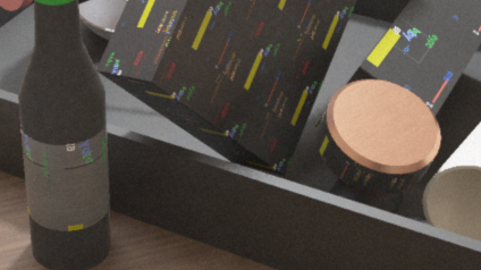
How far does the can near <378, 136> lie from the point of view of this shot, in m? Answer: Estimated at 0.793 m.
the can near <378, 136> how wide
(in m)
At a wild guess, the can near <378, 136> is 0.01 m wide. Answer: Just about 0.082 m.
